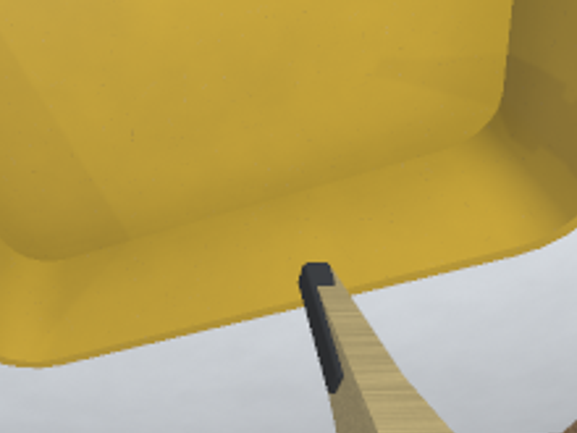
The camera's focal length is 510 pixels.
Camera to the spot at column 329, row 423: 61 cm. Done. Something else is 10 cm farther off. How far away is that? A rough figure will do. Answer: 71 cm
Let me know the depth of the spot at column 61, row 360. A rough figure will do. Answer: 27 cm
